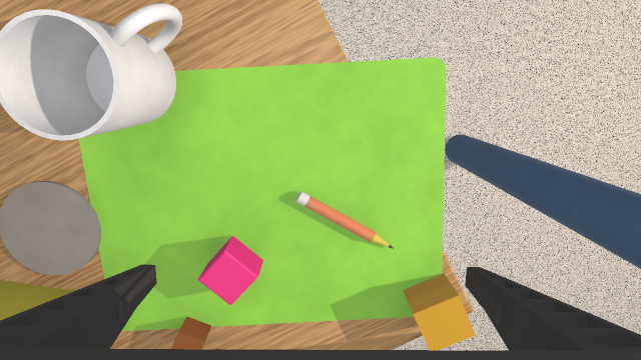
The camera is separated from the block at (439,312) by 335 millimeters.
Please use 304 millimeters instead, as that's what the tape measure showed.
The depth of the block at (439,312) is 304 millimeters.
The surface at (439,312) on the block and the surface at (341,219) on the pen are 100 millimeters apart.
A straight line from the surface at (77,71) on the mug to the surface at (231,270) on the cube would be 177 millimeters long.
